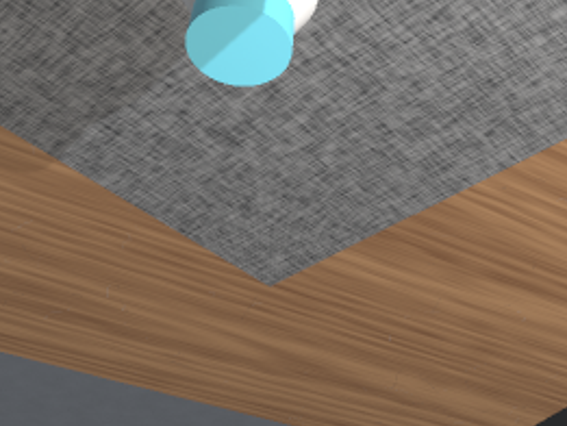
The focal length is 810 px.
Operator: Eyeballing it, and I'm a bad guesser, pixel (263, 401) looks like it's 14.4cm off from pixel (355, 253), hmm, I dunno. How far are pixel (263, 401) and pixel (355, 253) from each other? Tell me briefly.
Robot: Around 19.4cm.
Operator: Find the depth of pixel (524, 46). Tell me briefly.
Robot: That's 32.9cm.
